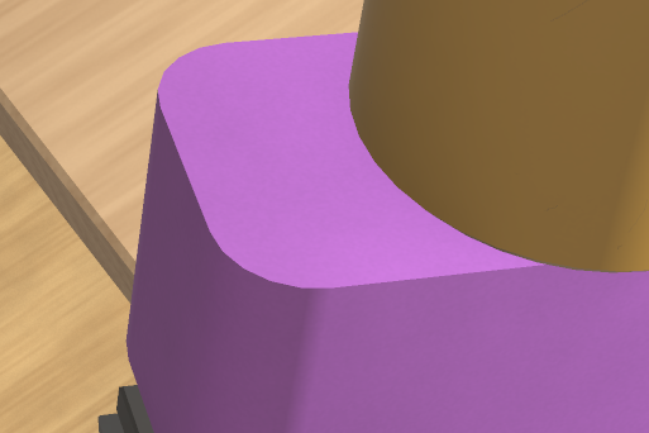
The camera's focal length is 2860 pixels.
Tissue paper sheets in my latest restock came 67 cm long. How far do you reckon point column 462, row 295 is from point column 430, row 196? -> About 1.5 cm.
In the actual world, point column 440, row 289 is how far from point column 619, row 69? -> About 4.4 cm.
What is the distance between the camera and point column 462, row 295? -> About 40 cm.
